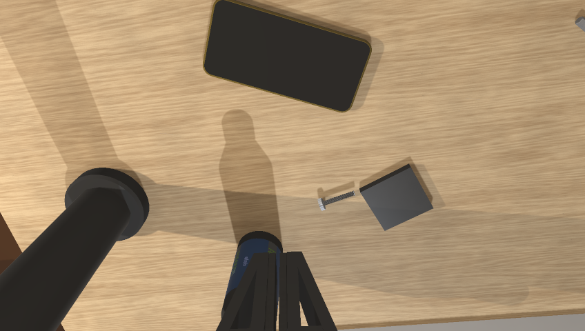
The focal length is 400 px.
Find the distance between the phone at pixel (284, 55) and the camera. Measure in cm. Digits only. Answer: 37.5
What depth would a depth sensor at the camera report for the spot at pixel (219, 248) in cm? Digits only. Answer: 49.1
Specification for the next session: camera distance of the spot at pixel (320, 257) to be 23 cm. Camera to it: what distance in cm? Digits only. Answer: 49.2
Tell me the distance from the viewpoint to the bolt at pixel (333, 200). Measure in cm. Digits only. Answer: 44.4
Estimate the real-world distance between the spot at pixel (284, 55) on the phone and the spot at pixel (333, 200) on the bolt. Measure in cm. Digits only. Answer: 16.8
